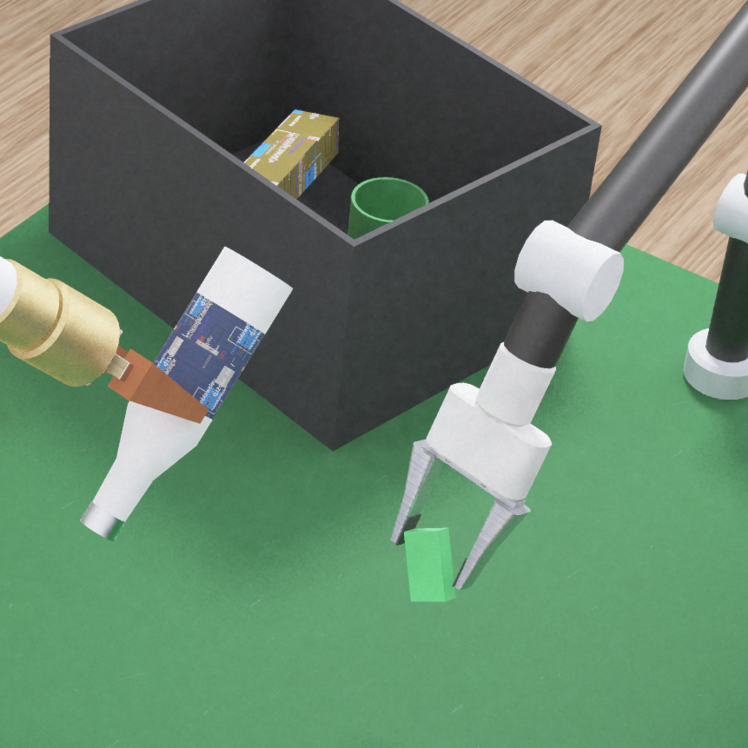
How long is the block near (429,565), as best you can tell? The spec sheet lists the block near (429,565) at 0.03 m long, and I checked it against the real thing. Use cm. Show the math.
Real size: about 3.0 cm (your figure)
So the length is 3.0 cm.
